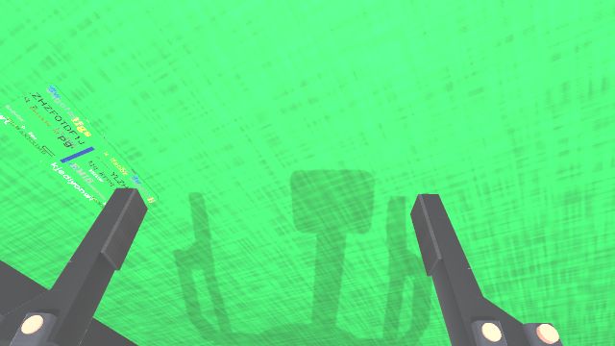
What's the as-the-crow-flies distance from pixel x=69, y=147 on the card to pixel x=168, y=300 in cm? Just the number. 16.3
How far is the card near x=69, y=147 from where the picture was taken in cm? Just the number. 18.8
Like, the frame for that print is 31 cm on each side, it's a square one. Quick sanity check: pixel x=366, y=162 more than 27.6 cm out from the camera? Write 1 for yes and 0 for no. 0
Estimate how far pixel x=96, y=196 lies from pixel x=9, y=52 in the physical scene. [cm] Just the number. 9.3
